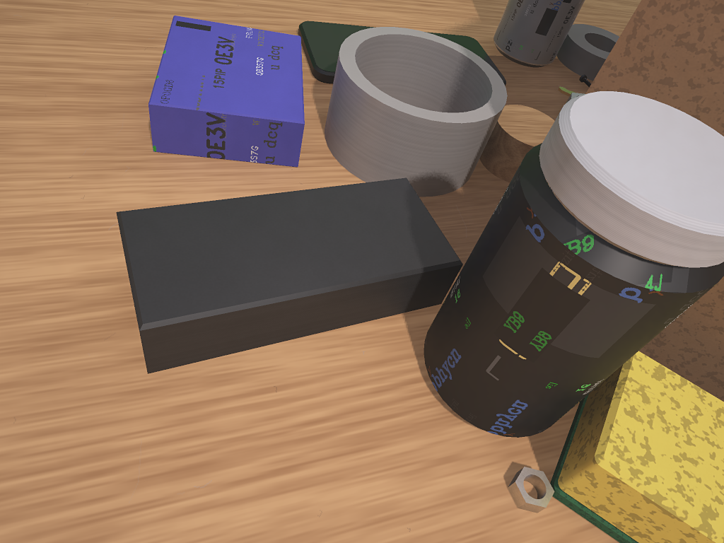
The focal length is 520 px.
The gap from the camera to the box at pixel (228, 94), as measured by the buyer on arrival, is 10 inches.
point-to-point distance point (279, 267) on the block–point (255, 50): 6 inches
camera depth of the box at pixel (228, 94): 10 inches
